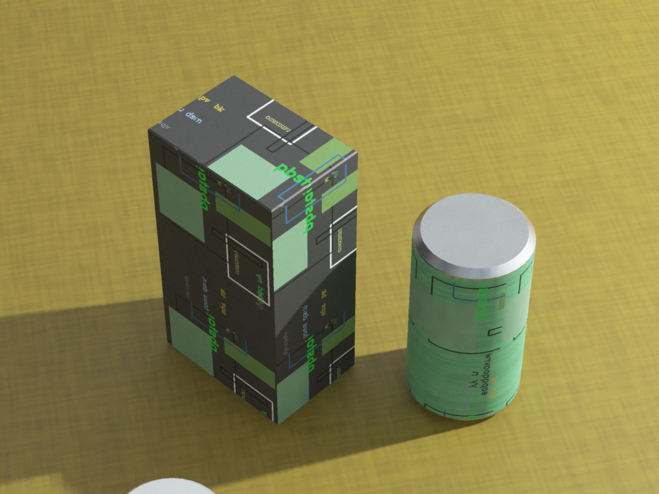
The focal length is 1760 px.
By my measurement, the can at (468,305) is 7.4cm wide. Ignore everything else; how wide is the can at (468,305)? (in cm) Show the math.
Physical size ≈ 7.4 cm (as stated)
There's nothing to calculate: the width is 7.4 cm.
